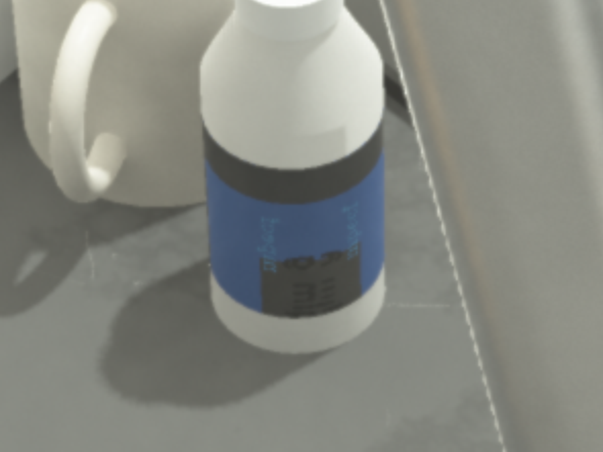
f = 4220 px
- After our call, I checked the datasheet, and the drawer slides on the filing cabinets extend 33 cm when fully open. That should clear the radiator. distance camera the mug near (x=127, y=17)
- Estimated at 122 cm.
